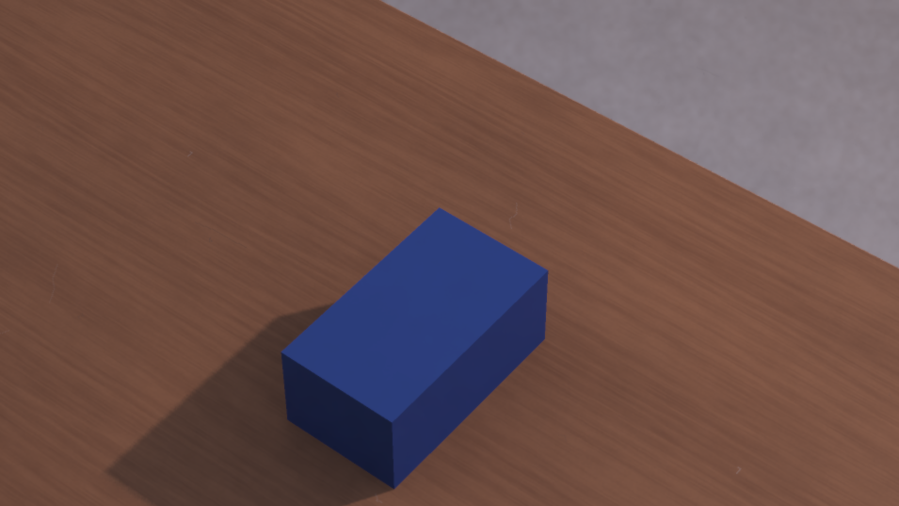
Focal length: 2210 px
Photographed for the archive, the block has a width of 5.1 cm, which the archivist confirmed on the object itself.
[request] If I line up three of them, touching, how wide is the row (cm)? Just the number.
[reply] 15.3
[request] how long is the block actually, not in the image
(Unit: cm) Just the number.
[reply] 8
